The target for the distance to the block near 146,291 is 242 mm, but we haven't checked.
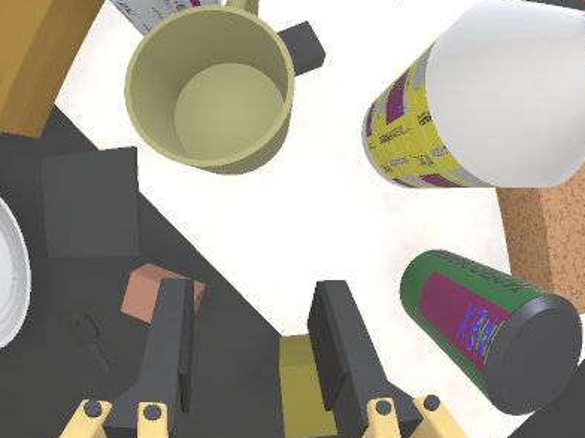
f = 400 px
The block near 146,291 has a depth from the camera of 227 mm.
